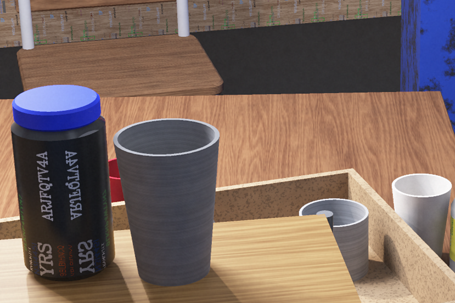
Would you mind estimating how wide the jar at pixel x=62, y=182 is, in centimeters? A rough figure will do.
Something like 7cm.
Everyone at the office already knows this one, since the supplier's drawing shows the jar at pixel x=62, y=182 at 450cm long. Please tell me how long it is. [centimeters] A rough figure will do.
About 14cm, going by the photo. Is 450cm a typo?
